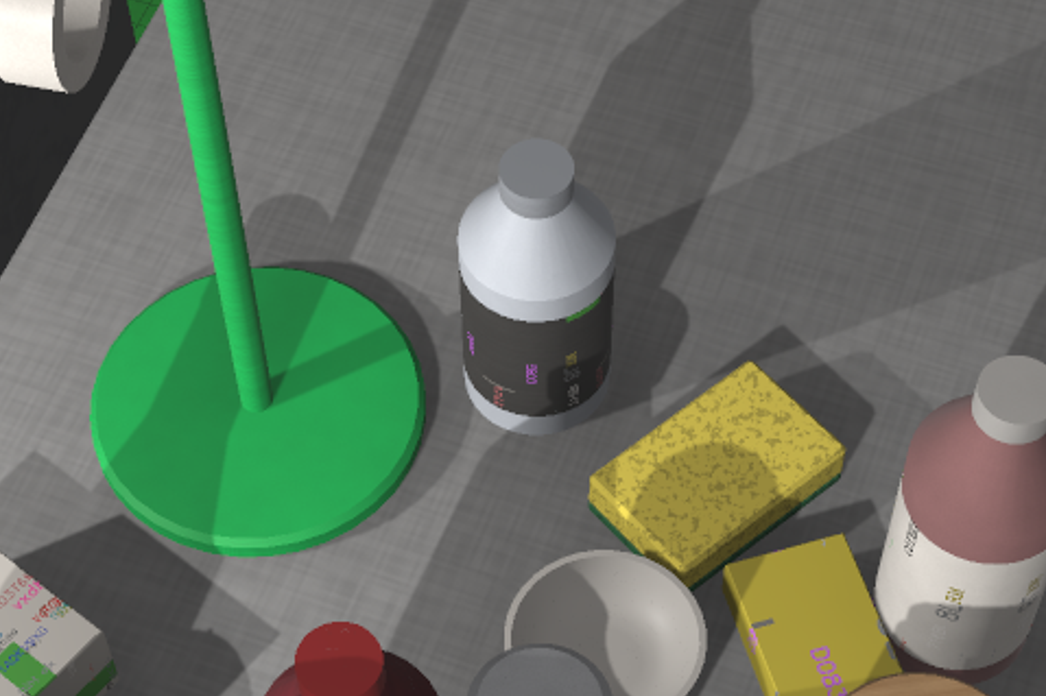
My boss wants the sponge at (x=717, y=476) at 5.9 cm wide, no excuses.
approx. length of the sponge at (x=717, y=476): 9.8 cm
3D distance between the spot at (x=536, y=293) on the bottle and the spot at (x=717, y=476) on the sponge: 11.6 cm
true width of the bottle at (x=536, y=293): 6.2 cm
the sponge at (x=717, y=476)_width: 6.5 cm
